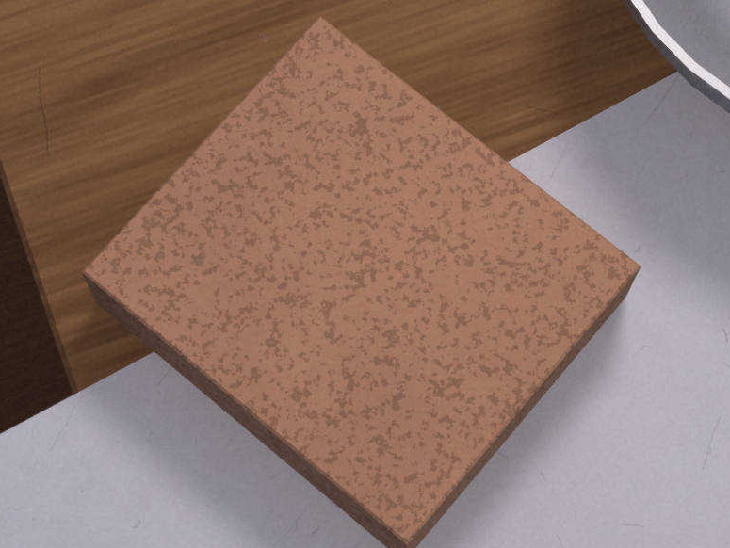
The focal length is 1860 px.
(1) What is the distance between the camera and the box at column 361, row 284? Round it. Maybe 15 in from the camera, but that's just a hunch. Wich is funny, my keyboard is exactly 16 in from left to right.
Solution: 22 in
